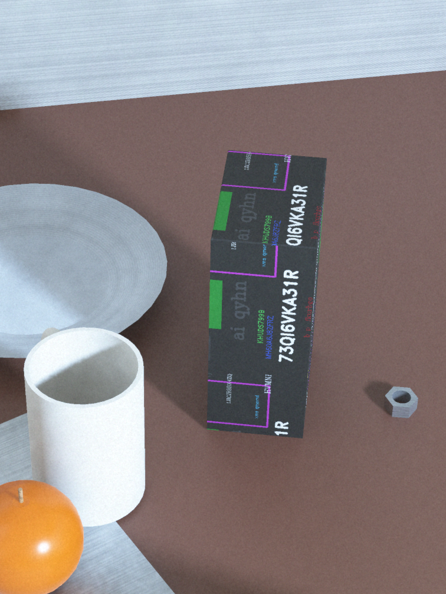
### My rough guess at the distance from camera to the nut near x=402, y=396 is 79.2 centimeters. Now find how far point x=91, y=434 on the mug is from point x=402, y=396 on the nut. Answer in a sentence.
A string stretched from point x=402, y=396 on the nut to point x=91, y=434 on the mug would measure 24.5 centimeters.

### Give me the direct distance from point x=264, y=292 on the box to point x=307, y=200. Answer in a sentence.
The 3D distance between point x=264, y=292 on the box and point x=307, y=200 comes to 6.4 centimeters.

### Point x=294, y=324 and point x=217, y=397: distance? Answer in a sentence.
From point x=294, y=324 to point x=217, y=397 it is 8.2 centimeters.

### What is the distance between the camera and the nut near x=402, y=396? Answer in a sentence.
The distance between the lens and the nut near x=402, y=396 is 109.8 centimeters.

